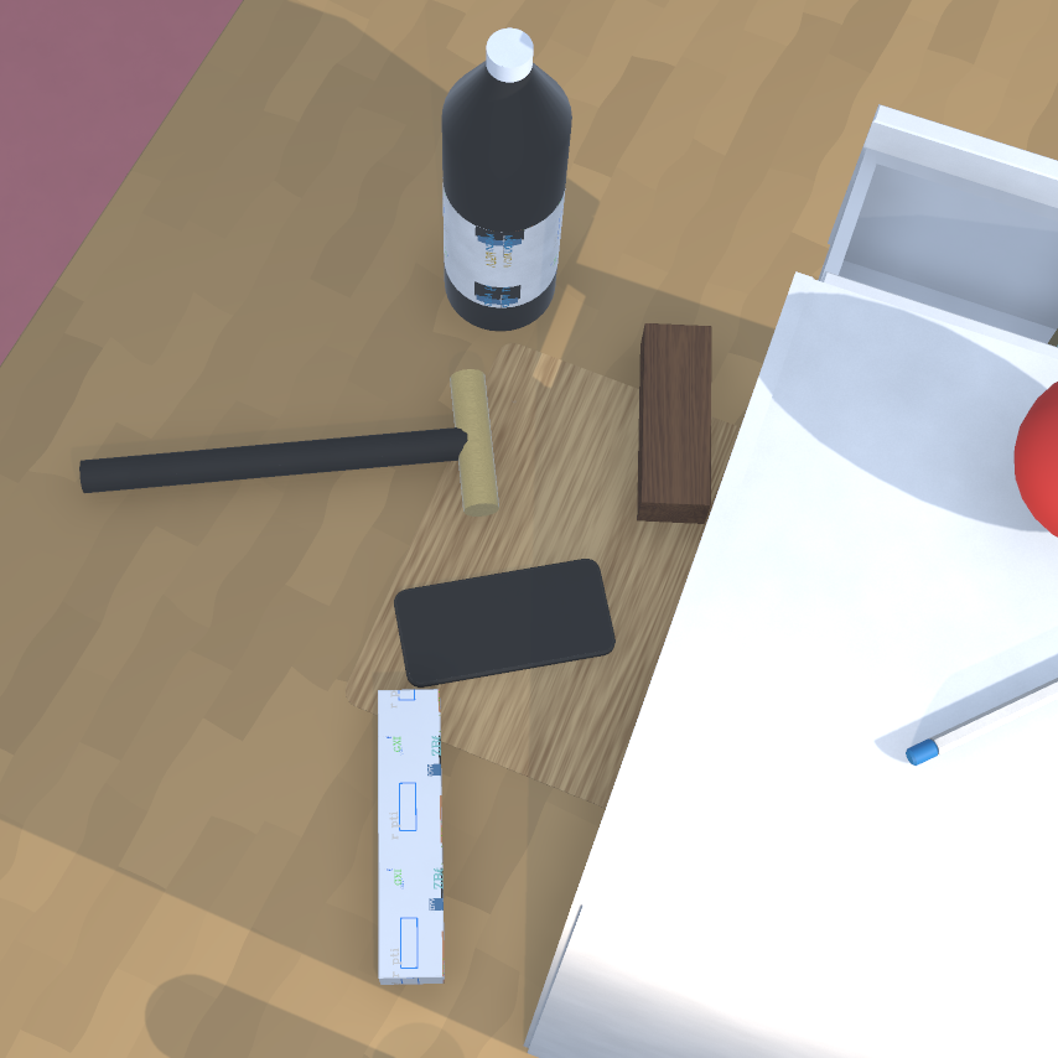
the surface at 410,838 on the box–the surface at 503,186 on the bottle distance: 18 in
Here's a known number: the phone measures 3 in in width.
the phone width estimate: 3 in
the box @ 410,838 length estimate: 8 in
